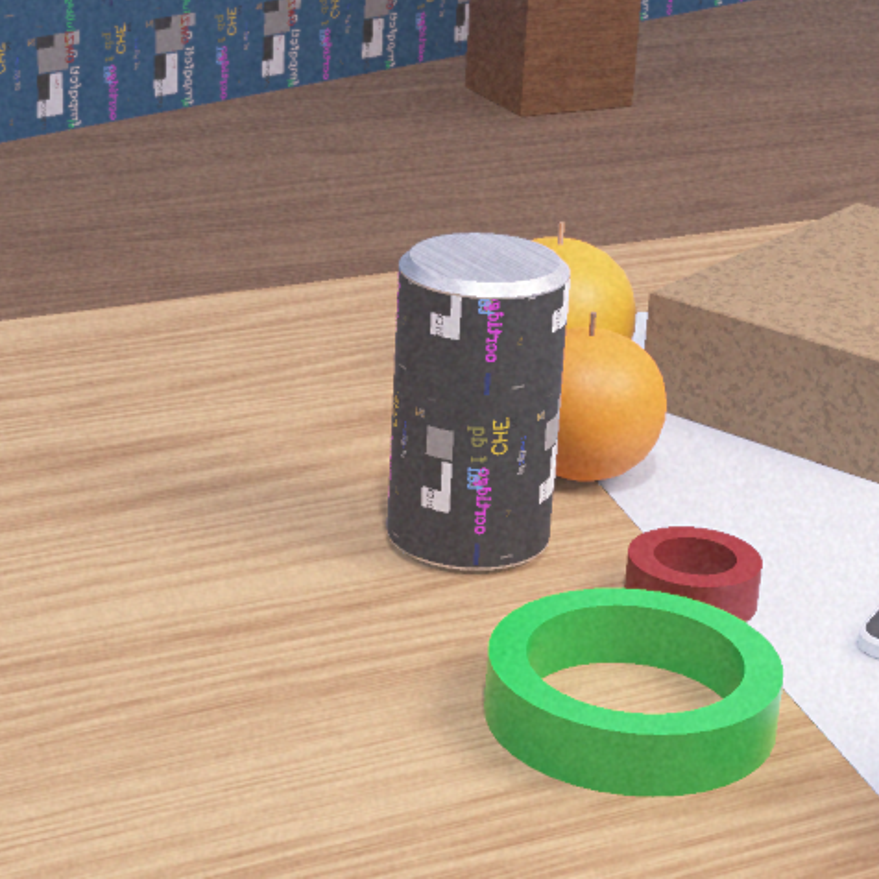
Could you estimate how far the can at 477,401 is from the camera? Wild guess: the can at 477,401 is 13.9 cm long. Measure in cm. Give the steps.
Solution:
Real span ~ 13.4 cm
Edge pixels: (461, 573), (487, 232)
Span in the image = sqrt((487 - 461)**2 + (573 - 232)**2) = 342 px
Focal length ~ 2210 px
Depth = focal length * real span / span in the image = 2210 * 13.4 / 342 = 86.6 cm
